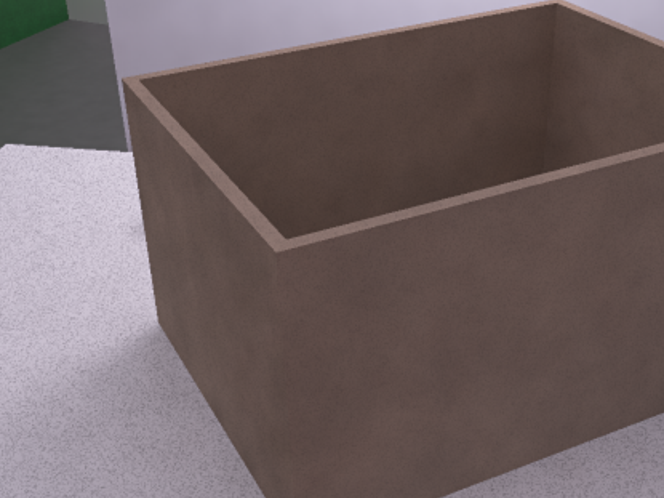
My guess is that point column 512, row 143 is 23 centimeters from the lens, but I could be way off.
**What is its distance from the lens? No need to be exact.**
roughly 96 centimeters

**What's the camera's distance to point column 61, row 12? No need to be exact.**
roughly 480 centimeters

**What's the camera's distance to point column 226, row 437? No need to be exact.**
roughly 75 centimeters

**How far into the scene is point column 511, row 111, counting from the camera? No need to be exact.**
roughly 94 centimeters

